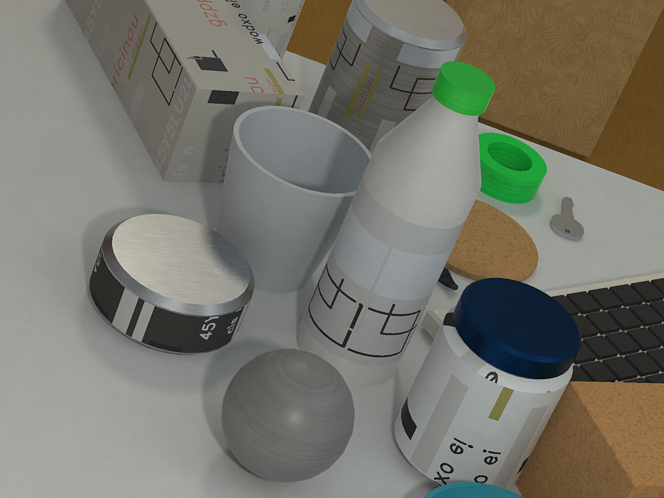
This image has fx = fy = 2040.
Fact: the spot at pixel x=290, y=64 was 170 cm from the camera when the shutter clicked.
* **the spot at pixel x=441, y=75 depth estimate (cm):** 127.4
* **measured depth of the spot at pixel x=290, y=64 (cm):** 170
